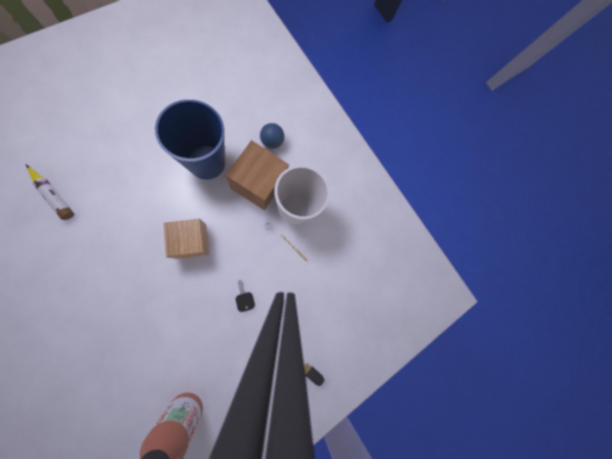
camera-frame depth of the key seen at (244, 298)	0.409 meters
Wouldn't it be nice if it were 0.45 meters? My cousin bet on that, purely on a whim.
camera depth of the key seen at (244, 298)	0.409 meters
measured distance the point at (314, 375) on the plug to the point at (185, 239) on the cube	0.265 meters
